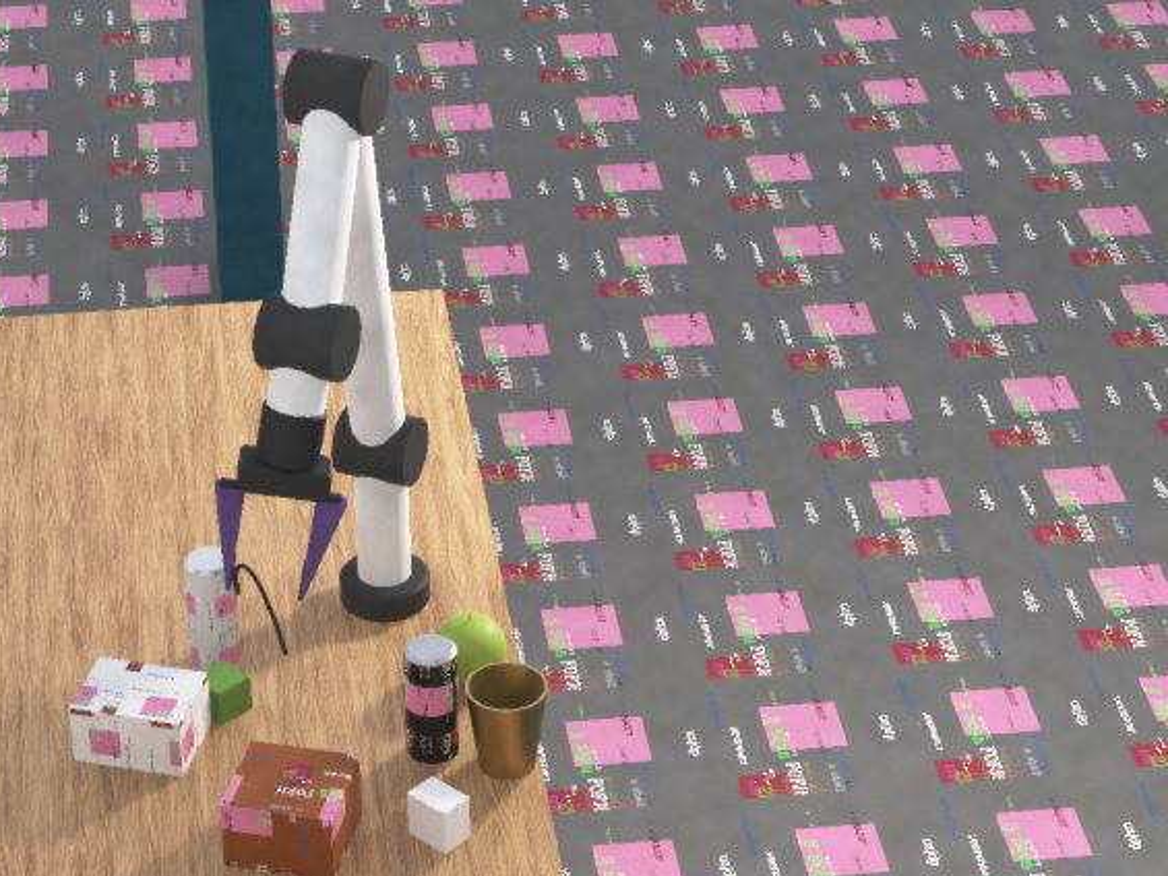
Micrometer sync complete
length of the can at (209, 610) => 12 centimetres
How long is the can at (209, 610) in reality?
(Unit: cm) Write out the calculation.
Physical span = 12.0 cm (from the question)
Answer: 12.0 cm
